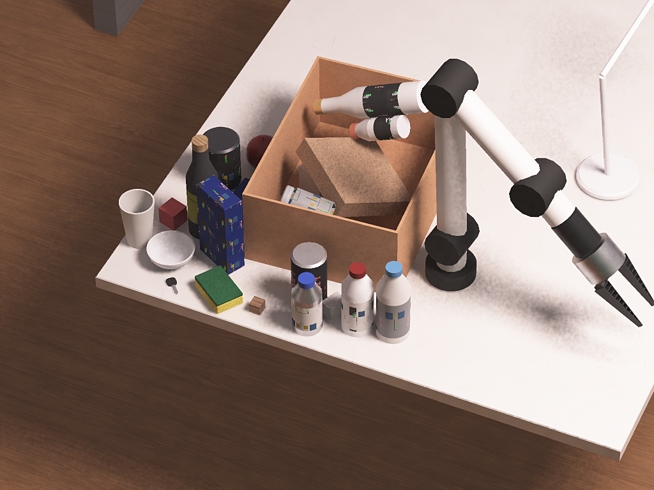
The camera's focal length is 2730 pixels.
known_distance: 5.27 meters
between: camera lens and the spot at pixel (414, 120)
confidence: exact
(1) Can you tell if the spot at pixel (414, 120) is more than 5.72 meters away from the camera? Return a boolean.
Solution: false
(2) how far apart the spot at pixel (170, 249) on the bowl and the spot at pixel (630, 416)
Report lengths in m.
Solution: 0.92 meters
